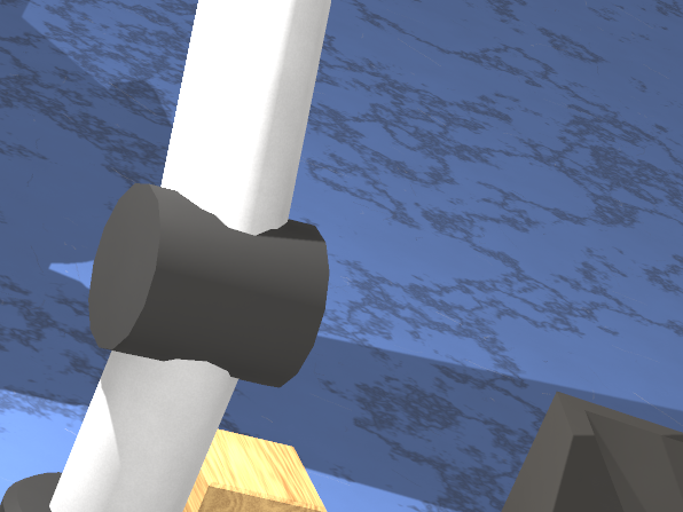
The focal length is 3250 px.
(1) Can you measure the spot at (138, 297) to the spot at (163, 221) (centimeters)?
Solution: About 2.8 centimetres
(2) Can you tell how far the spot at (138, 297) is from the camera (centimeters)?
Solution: About 112.1 centimetres
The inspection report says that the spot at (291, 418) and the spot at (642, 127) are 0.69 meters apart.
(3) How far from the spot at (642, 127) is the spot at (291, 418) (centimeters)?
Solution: 69 centimetres
